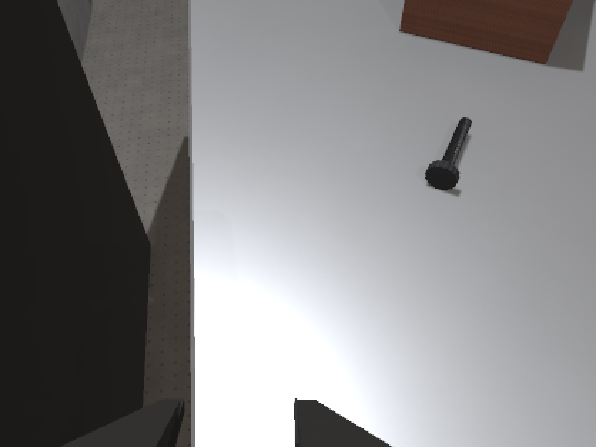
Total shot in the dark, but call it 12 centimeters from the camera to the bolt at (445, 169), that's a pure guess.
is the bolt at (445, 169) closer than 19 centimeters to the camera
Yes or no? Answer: no
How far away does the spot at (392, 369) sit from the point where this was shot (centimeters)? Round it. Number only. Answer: 19
